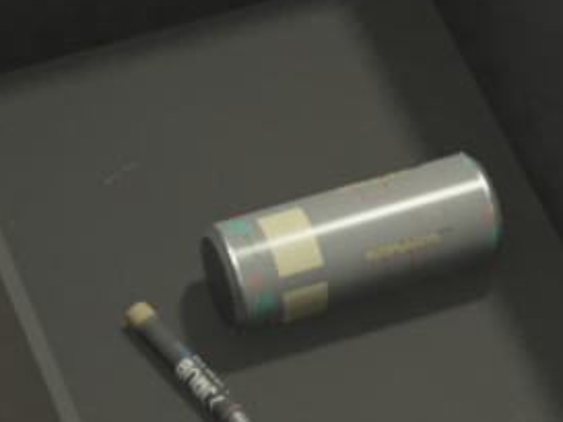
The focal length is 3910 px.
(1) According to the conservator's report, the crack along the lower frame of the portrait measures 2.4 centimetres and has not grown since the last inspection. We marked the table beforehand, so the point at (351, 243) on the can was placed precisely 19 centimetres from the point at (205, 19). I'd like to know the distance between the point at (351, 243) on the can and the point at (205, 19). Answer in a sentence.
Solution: I get 19 centimetres.
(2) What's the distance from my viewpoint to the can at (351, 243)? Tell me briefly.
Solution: 177 centimetres from the camera.
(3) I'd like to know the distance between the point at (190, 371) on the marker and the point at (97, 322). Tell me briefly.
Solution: 6 centimetres
